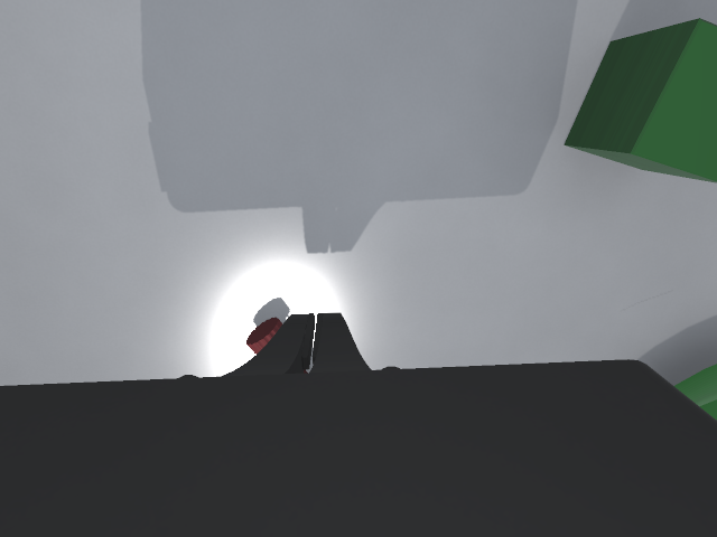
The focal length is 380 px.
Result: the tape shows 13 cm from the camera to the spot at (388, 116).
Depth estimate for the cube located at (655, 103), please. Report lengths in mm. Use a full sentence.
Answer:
Relative to the camera, the cube located at (655, 103) sits at a depth of 102 millimetres.
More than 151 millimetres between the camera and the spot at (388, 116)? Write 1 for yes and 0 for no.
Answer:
0
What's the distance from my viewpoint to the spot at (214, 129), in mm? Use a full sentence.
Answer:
The camera is separated from the spot at (214, 129) by 127 millimetres.
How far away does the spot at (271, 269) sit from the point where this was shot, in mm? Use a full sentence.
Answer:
The depth of the spot at (271, 269) is 148 millimetres.
